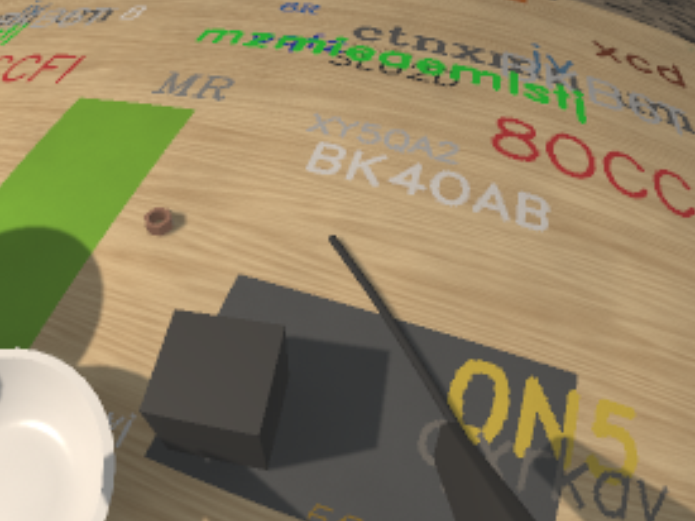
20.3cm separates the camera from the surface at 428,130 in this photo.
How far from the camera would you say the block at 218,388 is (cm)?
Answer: 10.5 cm
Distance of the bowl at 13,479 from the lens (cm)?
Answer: 10.8 cm
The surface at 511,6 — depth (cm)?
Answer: 28.5 cm
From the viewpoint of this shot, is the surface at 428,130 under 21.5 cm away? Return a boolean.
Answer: True
